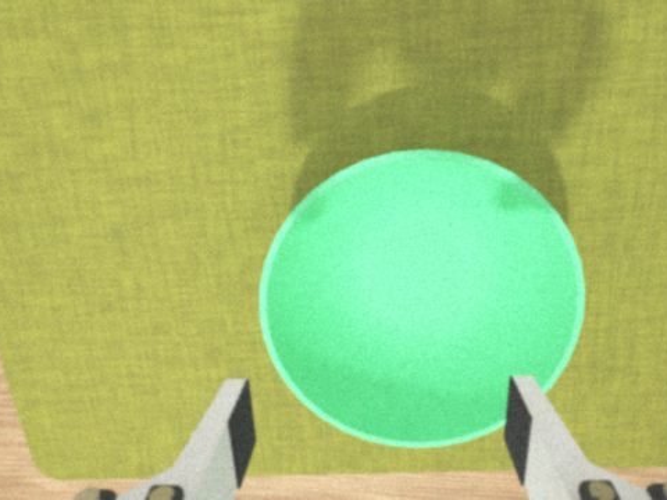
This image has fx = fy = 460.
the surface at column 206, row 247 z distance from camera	260 mm
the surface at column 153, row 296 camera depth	272 mm
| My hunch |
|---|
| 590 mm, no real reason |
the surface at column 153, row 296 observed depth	272 mm
